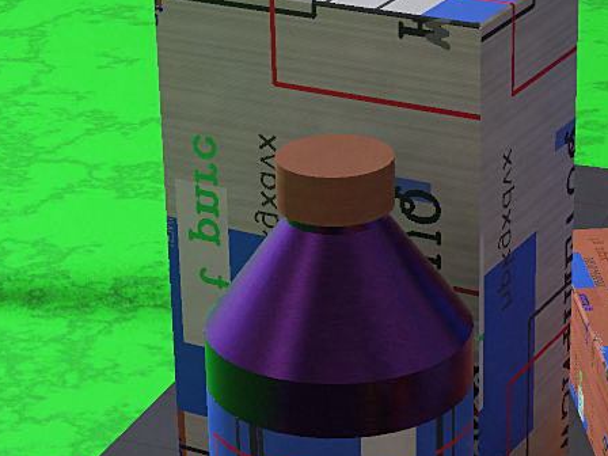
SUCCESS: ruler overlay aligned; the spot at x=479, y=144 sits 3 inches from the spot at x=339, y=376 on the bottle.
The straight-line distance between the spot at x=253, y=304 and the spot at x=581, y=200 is 13 inches.
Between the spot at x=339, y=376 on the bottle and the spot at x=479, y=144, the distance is 3 inches.
